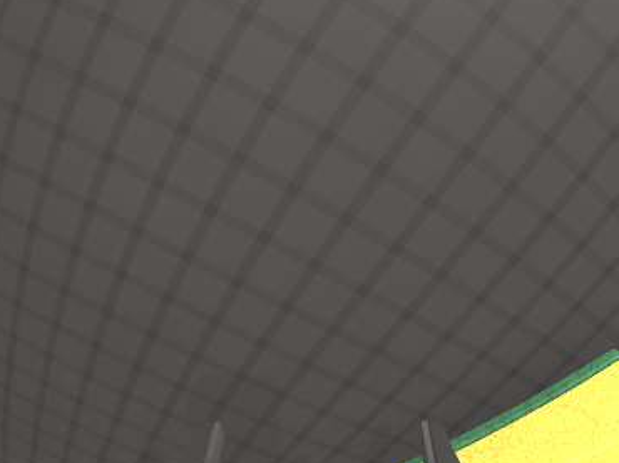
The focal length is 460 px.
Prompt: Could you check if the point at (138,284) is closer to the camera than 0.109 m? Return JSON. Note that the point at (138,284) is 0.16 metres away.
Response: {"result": false}

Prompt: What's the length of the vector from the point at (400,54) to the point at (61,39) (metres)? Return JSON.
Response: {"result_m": 0.106}

